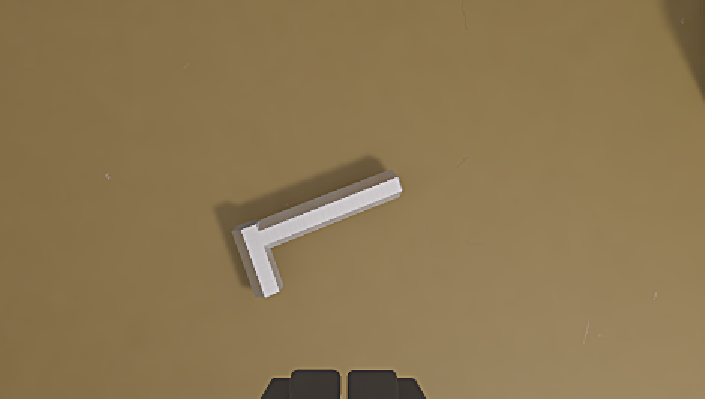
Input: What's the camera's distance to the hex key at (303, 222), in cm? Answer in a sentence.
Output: Its depth is about 23.3cm.
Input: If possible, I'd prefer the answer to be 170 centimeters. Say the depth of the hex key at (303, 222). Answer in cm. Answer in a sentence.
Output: Its depth is about 23.3cm.
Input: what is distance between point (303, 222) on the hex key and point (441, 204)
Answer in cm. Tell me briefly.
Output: Roughly 4.4cm.
